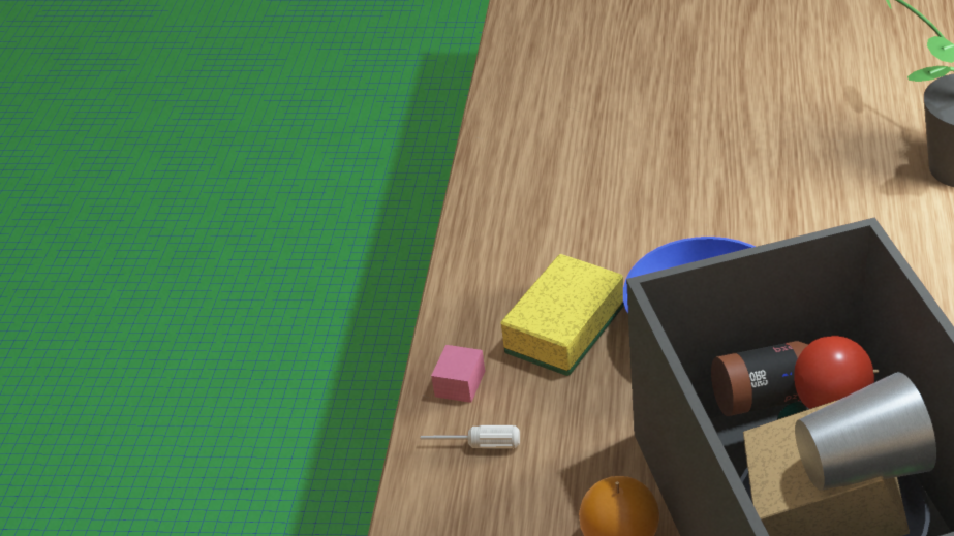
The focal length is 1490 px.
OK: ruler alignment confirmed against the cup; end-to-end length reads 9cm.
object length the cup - 9cm.
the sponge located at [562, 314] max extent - 10.6cm.
